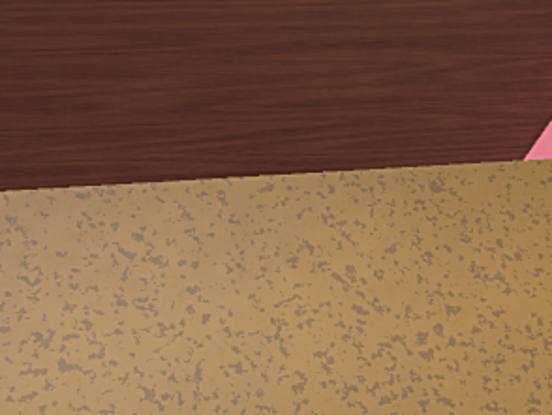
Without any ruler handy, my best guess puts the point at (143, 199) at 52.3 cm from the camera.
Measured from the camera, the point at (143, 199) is 36.9 cm away.
